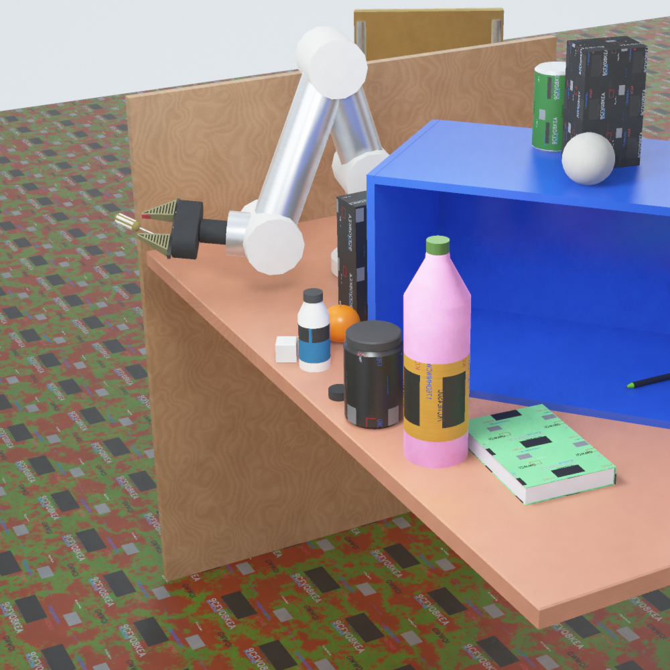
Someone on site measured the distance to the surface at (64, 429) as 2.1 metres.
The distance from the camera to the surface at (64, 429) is 2.1 metres.
